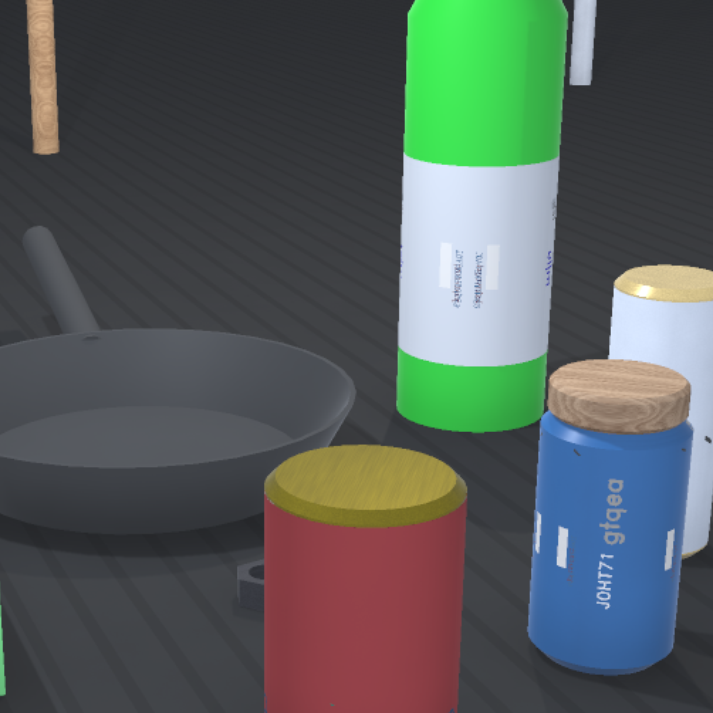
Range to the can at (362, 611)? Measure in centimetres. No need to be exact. about 60 centimetres
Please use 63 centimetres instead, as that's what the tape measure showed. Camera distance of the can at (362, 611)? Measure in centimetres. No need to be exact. 63 centimetres
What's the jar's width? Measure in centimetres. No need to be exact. about 6 centimetres
